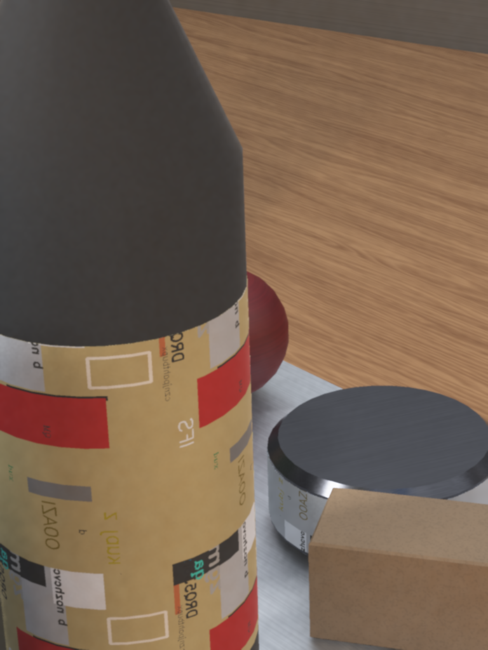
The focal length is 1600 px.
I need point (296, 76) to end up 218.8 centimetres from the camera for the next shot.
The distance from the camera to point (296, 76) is 394.2 centimetres.
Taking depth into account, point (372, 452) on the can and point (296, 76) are 343.5 centimetres apart.
